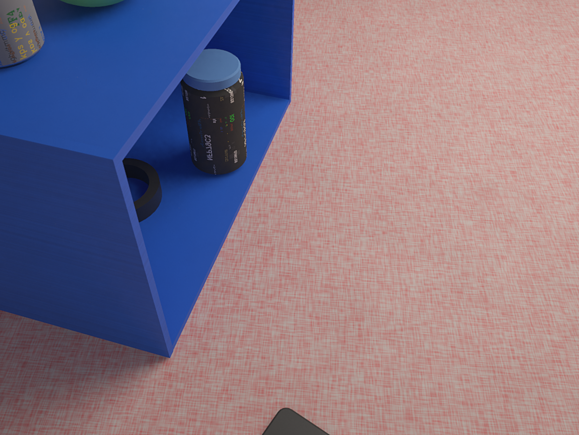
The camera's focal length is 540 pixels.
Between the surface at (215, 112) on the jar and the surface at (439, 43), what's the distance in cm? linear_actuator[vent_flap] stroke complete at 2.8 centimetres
53.5 centimetres
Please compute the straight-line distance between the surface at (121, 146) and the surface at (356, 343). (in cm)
33.6 centimetres
